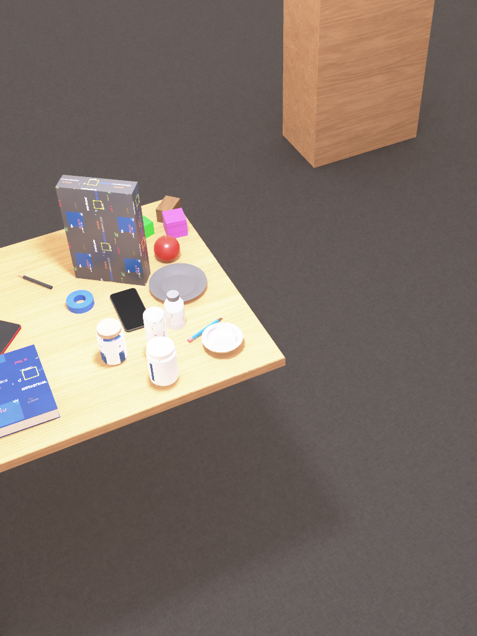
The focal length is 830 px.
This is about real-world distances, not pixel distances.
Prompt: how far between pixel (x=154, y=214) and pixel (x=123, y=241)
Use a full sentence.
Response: In the real scene, pixel (x=154, y=214) and pixel (x=123, y=241) are separated by 0.34 m, point to point.

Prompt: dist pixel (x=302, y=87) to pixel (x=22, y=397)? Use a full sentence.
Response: In the real scene, pixel (x=302, y=87) and pixel (x=22, y=397) are separated by 2.29 m, point to point.

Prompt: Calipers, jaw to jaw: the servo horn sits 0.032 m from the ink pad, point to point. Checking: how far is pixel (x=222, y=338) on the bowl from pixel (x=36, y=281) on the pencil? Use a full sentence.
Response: The Euclidean distance from pixel (x=222, y=338) on the bowl to pixel (x=36, y=281) on the pencil measures 0.55 m.

